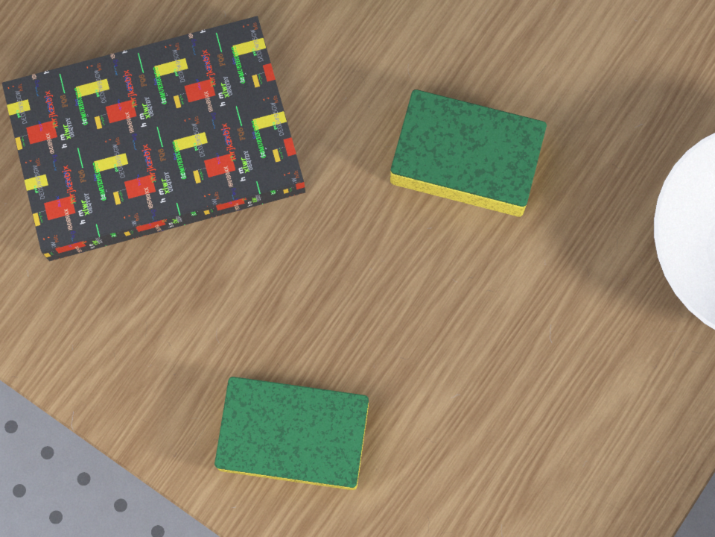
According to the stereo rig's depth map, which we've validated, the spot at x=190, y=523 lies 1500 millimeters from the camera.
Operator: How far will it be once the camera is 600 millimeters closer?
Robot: 900 millimeters.
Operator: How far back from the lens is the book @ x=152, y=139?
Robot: 935 millimeters.
